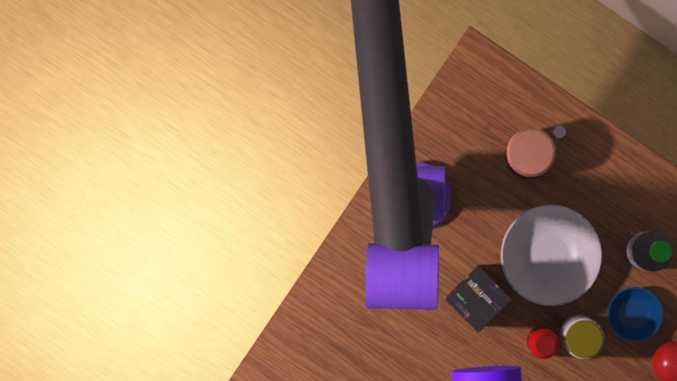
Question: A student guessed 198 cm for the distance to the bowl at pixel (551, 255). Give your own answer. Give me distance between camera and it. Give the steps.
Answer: Actual size ≈ 15.5 cm
Edges: (501, 255), (601, 255)
Apparent size = 601 - 501 = 100 px
Focal length ≈ 1570 px
Depth = focal length × actual size / apparent size = 1570 × 15.5 / 100 = 243.3 cm
